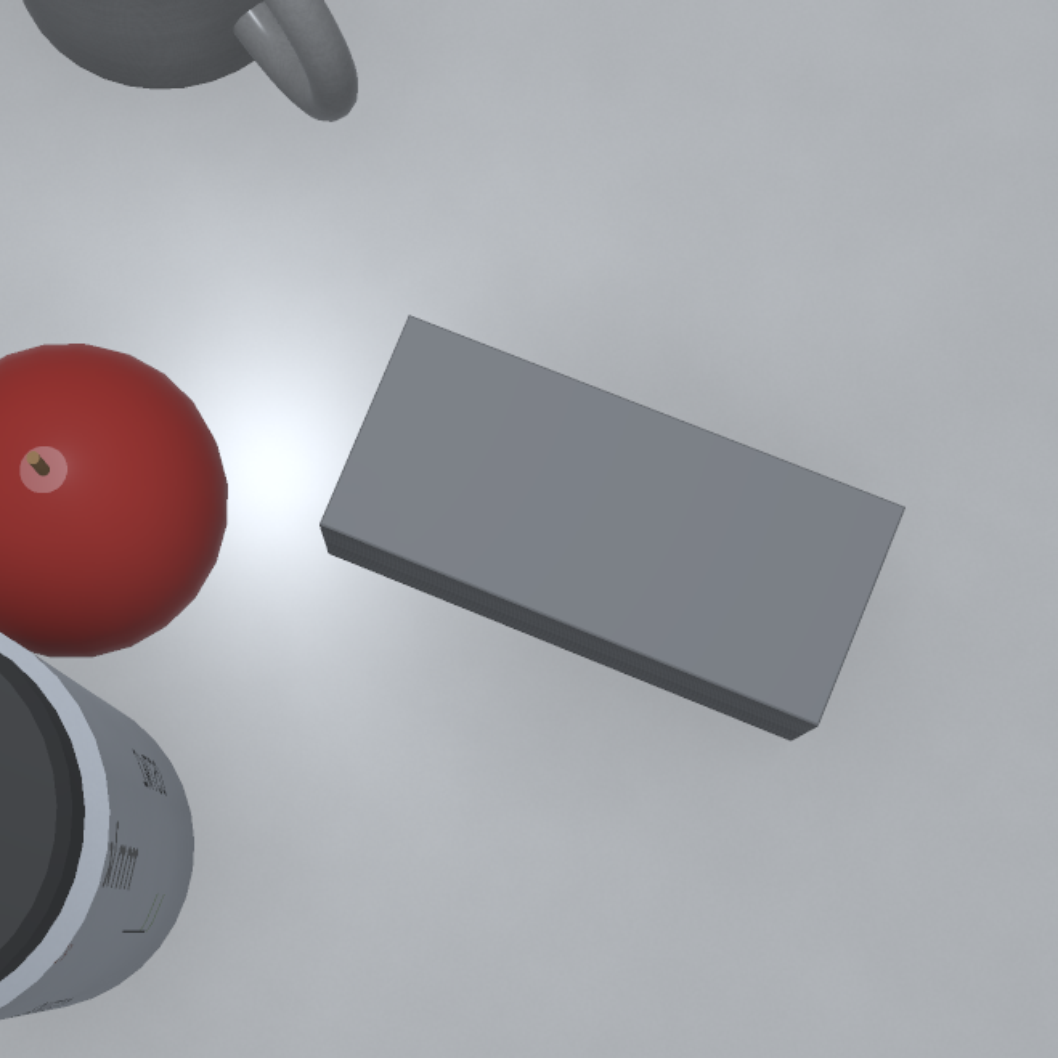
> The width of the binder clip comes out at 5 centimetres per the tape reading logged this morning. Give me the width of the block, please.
5.1 centimetres
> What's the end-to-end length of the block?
10.5 centimetres
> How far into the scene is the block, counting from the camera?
41.3 centimetres
